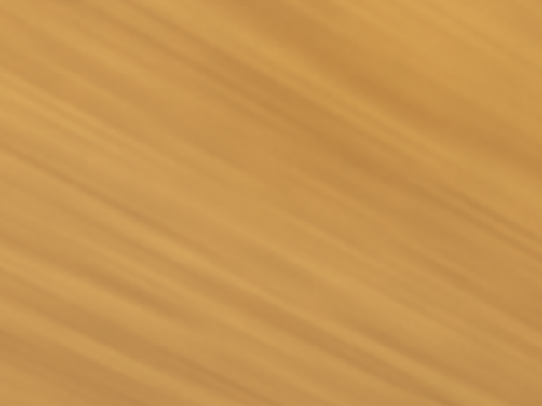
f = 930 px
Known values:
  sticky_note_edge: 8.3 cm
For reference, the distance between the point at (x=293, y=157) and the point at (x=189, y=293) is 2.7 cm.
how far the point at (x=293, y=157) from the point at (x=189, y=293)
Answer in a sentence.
It comes to 2.7 cm.
